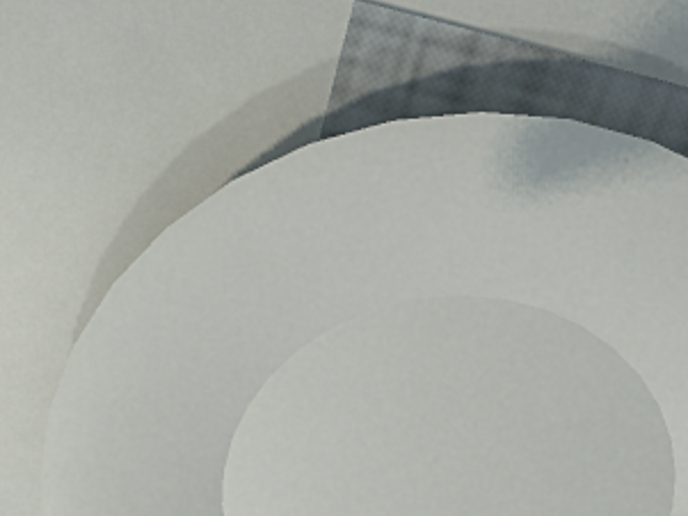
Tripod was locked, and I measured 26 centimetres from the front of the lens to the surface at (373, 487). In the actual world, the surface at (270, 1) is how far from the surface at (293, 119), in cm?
Around 3 centimetres
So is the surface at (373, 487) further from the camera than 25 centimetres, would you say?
Yes
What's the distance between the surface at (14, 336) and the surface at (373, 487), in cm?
Around 11 centimetres
